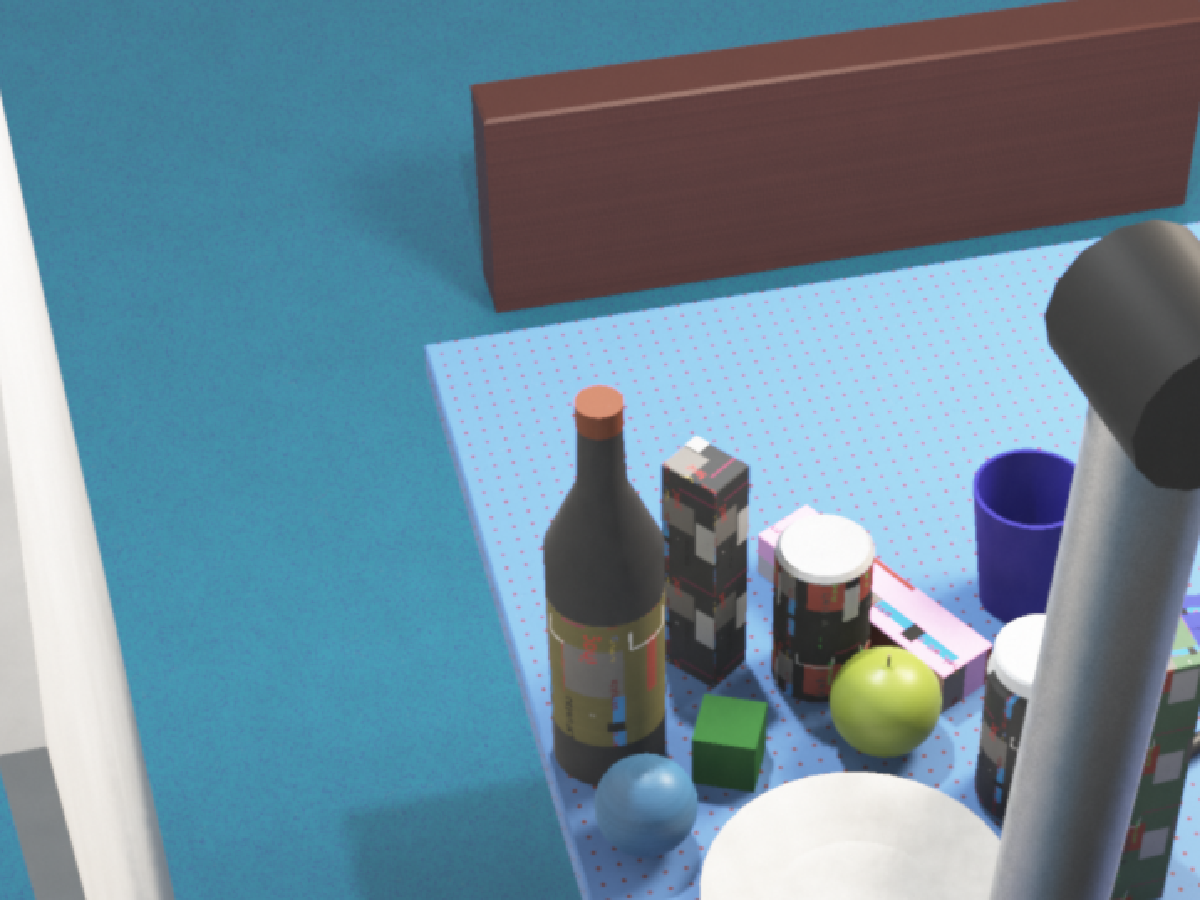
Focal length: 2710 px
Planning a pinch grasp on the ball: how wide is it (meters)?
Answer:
roughly 0.06 m
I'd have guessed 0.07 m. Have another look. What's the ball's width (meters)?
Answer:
roughly 0.06 m
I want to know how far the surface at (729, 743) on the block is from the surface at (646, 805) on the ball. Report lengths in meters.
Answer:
roughly 0.09 m
